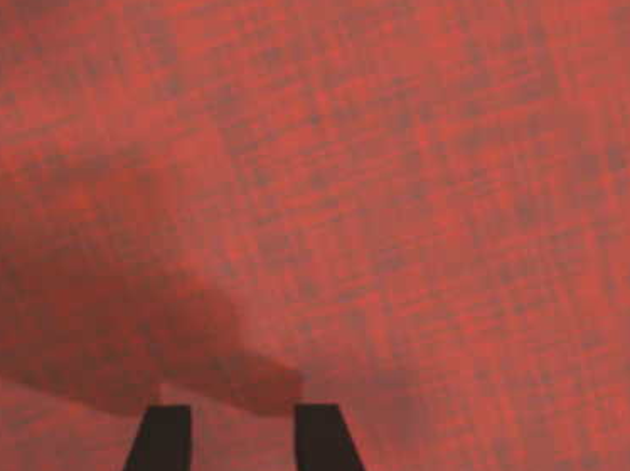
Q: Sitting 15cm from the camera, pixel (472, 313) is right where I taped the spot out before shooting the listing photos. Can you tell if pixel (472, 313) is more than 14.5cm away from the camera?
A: yes
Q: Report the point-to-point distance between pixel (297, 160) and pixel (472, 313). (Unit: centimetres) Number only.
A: 4.4
